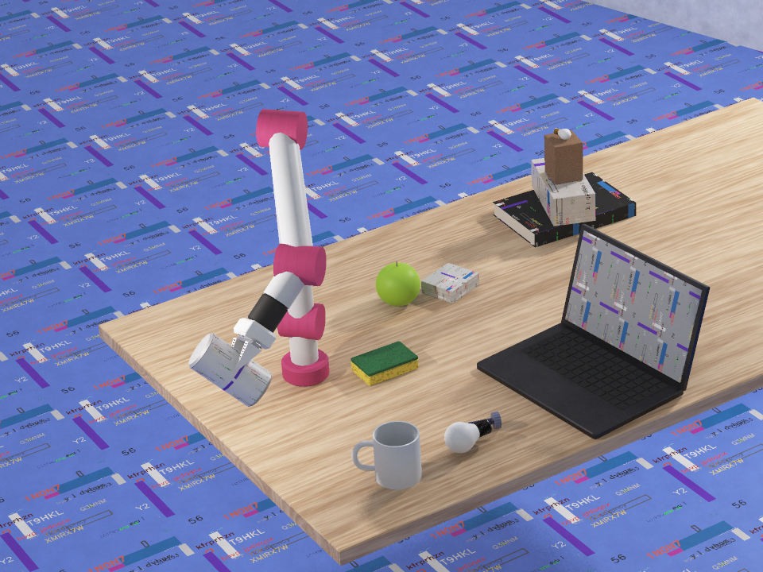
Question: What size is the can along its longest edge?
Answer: Somewhere around 0.4 ft.

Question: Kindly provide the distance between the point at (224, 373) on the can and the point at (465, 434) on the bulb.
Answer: About 1.4 ft apart.

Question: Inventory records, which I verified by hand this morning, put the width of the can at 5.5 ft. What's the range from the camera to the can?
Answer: The camera is 11.4 ft from the can.

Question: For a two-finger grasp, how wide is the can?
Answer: I think there's been a mix-up: it looks like 0.2 ft, not 5.5 ft.

